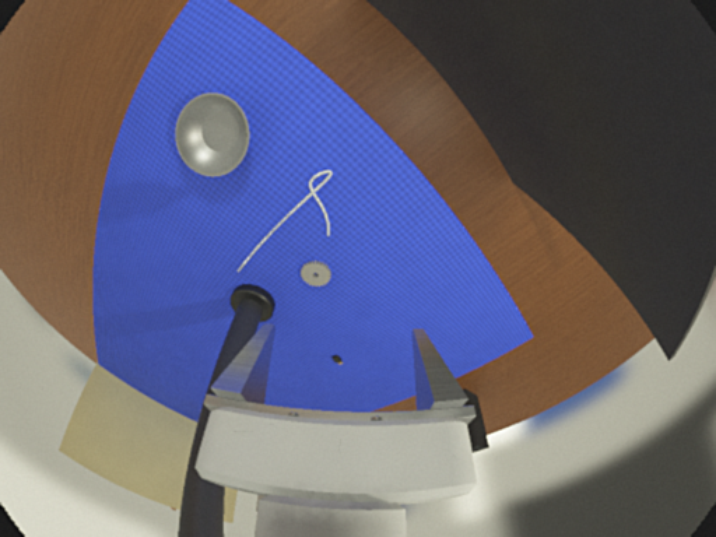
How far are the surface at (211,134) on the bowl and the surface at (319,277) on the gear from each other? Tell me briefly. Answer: Around 282 mm, point to point.
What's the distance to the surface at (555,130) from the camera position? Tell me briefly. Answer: 365 mm or so.
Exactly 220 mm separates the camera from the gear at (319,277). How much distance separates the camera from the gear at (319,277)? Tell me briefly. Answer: Depth: 220 mm.
